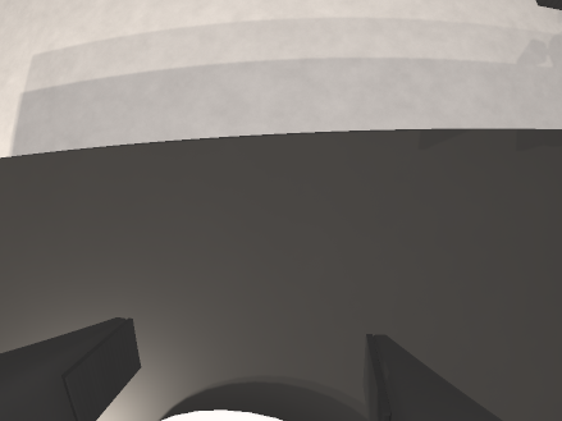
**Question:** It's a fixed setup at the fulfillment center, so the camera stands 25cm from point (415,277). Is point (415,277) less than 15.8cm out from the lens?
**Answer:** No.

